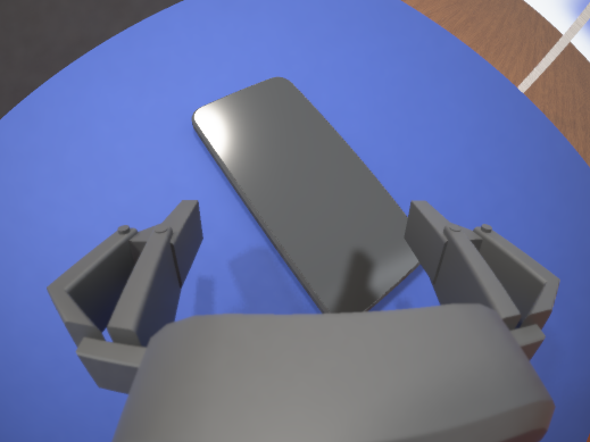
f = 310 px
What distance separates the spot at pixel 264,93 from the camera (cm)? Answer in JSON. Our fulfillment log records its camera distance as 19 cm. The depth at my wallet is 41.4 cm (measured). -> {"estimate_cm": 19}
